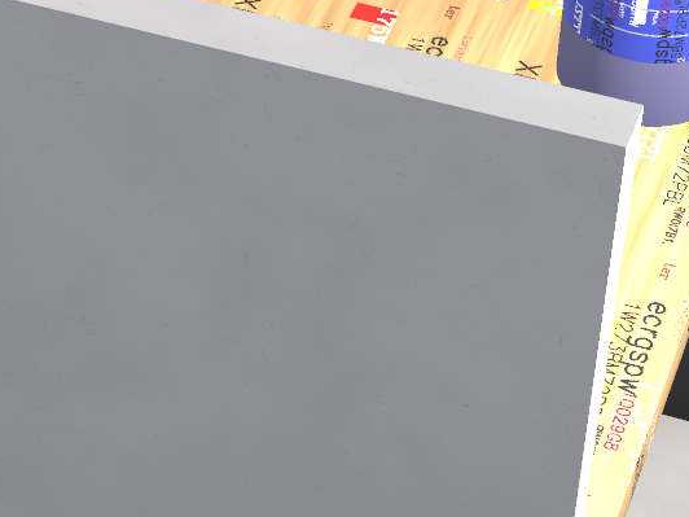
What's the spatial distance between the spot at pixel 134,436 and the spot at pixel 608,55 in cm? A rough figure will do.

45

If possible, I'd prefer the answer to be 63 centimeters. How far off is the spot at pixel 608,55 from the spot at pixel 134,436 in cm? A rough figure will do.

45

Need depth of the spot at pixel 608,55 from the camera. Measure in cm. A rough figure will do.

122

